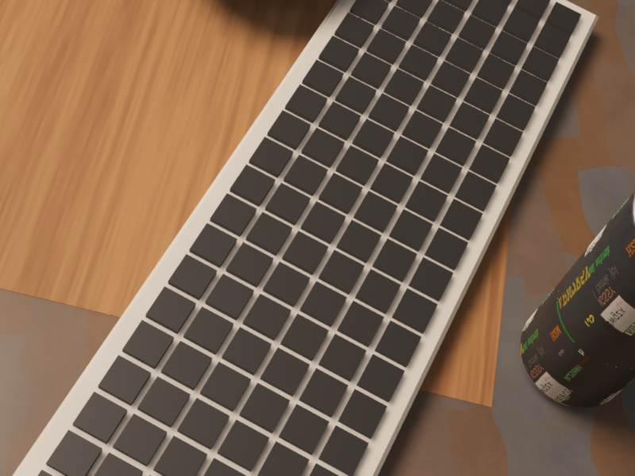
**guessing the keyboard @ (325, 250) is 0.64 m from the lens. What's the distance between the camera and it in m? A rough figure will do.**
0.49 m

